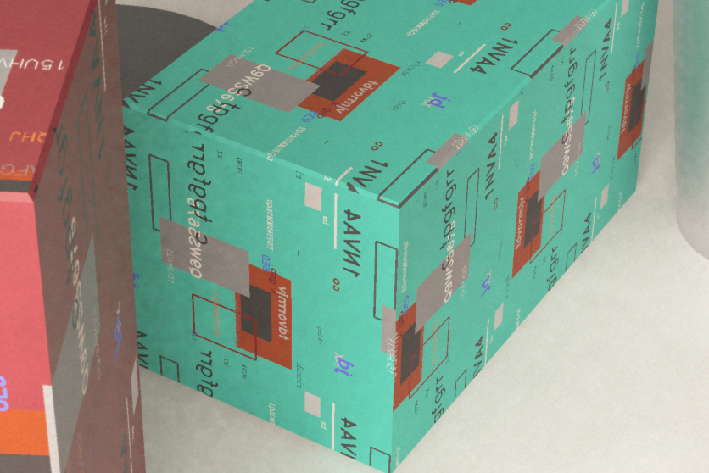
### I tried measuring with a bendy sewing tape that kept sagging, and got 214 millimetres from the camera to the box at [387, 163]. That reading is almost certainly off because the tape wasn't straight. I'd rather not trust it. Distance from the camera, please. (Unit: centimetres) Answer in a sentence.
It's roughly 40.4 centimetres from the lens.

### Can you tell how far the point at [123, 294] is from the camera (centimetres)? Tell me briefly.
31.5 centimetres.

